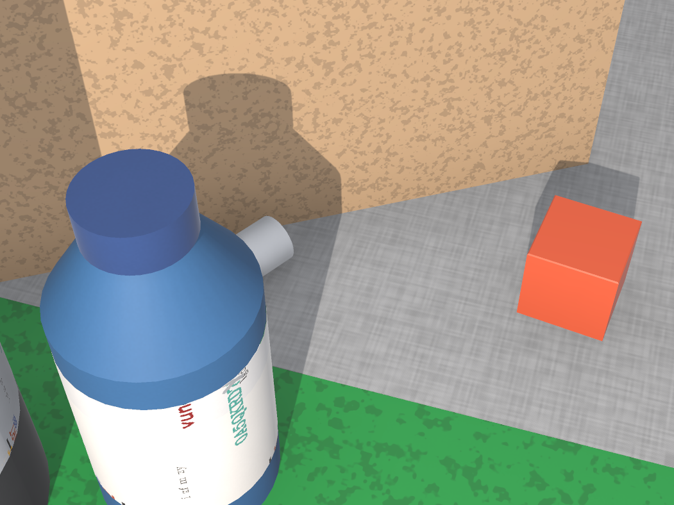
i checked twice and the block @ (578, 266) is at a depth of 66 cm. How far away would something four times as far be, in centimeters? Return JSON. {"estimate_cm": 264}
